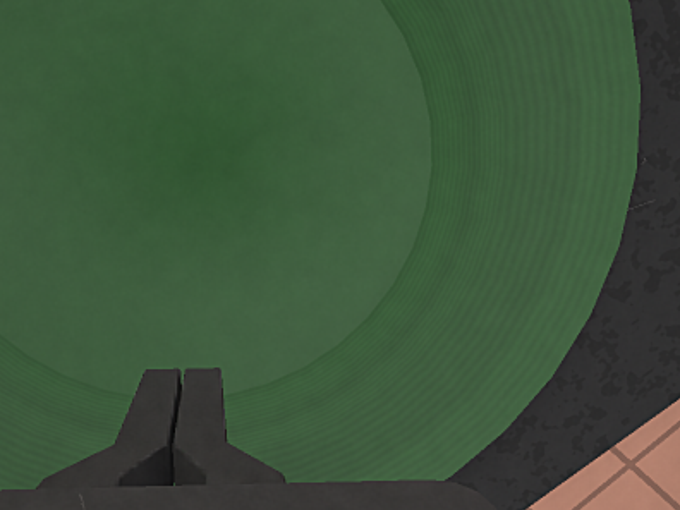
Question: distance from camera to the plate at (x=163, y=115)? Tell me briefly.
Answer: Approximately 19.3 cm.

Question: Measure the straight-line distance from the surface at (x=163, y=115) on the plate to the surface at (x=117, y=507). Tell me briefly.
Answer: About 13 cm.

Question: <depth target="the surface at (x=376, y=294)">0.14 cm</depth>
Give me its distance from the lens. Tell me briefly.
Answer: That 0.14 cm doesn't fit this picture. I'd estimate 22.3 cm.

